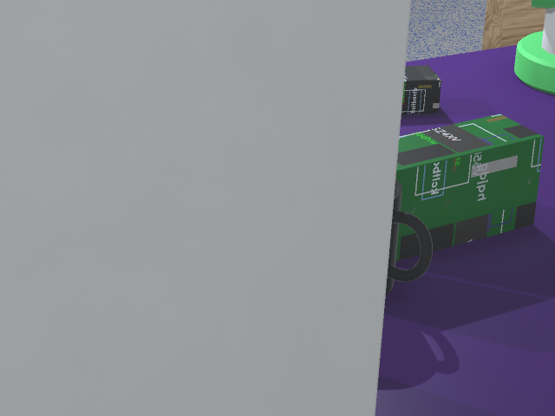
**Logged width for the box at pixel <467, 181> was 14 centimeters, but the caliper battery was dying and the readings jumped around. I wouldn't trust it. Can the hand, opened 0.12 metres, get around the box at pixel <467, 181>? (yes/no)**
Yes

